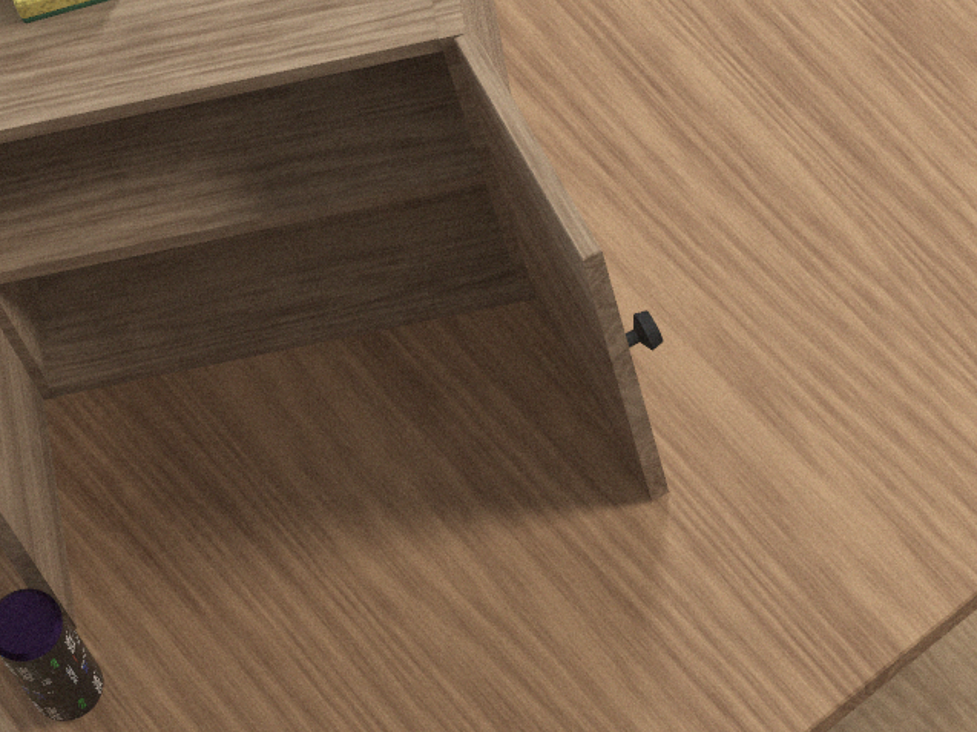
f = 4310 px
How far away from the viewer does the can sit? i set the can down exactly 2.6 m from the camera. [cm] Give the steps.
Depth ≈ 260.0 cm (from the question)
No estimate is needed, so the answer is 260.0 cm.
